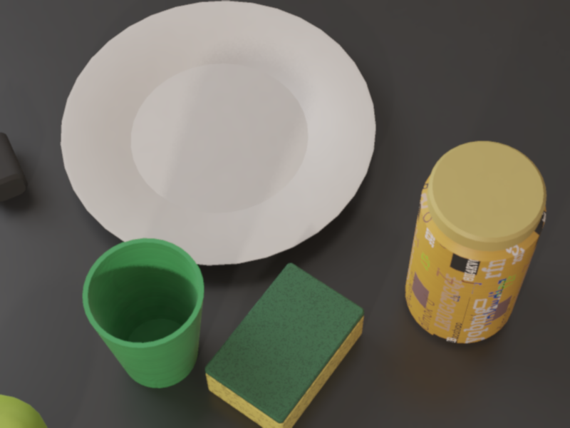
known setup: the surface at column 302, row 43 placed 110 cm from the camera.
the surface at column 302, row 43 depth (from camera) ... 110 cm
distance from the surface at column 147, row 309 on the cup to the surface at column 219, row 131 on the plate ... 19.2 cm
